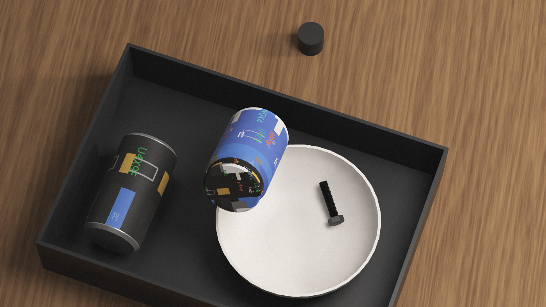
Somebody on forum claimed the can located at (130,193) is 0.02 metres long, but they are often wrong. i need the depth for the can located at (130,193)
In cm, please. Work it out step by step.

Real size: about 13.4 cm
Edges: (106, 248), (154, 137)
Apparent size = sqrt((154 - 106)^2 + (248 - 137)^2) = 121 px
Focal length: about 1700 px
Depth = focal length * real size / apparent size = 1700 * 13.4 / 121 = 188.3 cm
